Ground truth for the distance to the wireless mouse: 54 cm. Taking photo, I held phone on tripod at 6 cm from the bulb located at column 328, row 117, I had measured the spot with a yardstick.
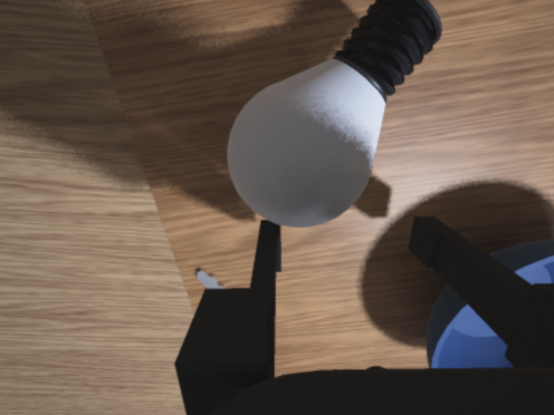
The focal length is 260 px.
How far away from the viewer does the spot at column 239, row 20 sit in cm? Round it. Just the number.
9
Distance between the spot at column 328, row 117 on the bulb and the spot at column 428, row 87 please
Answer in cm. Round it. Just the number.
6
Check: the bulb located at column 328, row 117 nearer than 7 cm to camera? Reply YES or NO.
YES
